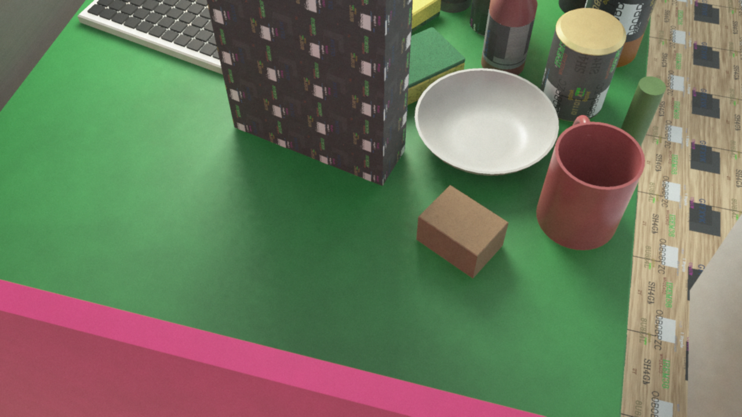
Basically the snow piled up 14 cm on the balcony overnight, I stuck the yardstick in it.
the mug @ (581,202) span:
12.9 cm
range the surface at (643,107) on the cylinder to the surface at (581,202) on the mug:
15.5 cm
